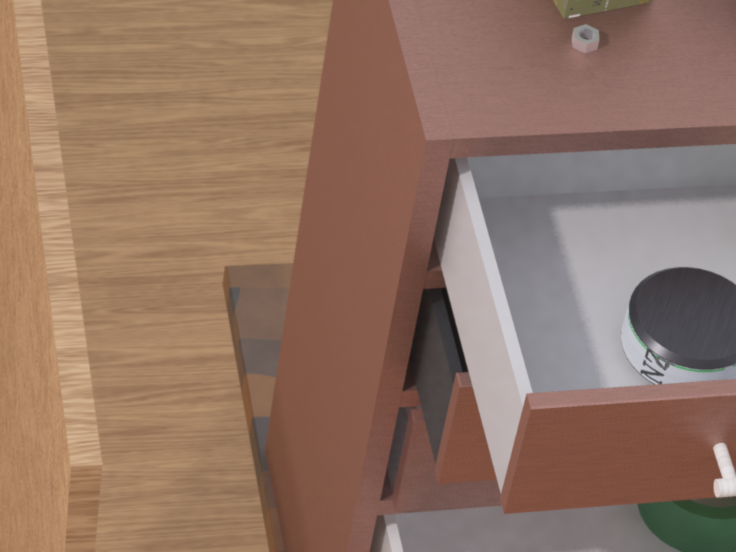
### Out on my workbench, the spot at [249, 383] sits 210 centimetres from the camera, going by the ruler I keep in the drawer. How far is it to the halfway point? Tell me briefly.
That comes to 105 centimetres.

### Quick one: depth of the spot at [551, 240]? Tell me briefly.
The depth of the spot at [551, 240] is 162 centimetres.

